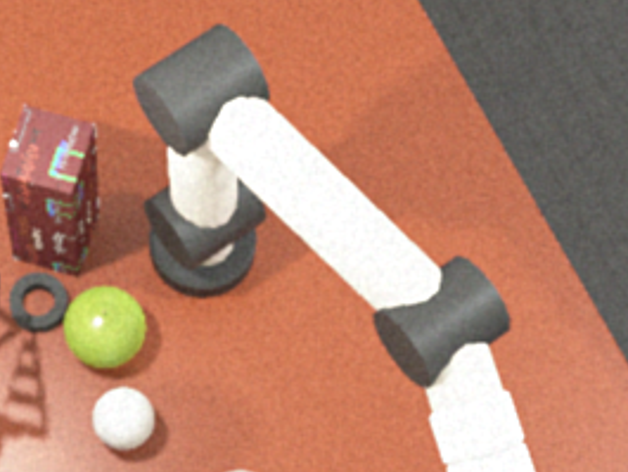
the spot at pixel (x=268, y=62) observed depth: 2.17 m
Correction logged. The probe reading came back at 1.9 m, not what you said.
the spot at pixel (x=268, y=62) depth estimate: 1.9 m
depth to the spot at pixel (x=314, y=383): 1.79 m
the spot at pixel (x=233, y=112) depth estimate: 1.54 m
